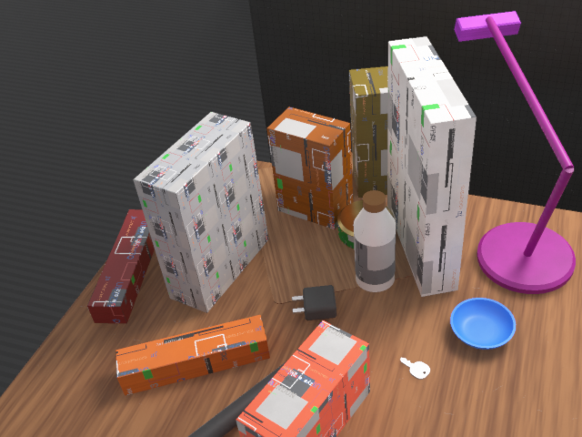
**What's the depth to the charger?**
923 millimeters.

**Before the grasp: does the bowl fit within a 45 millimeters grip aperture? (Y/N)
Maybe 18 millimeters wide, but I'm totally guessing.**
N.

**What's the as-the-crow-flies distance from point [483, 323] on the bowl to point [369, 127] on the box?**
334 millimeters.

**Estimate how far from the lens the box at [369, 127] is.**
1033 millimeters.

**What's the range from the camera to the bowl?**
916 millimeters.

